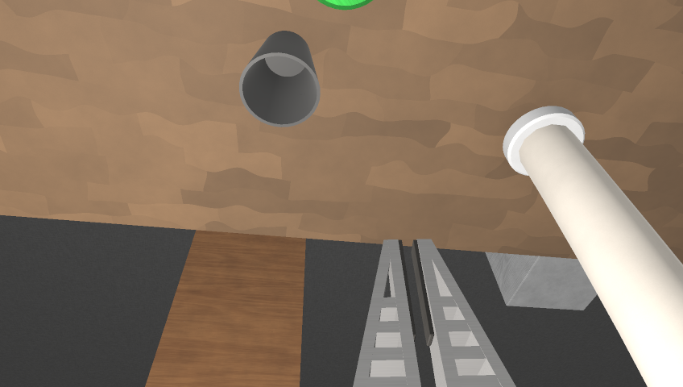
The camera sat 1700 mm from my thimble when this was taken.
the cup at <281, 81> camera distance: 443 mm
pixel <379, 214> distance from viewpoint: 590 mm
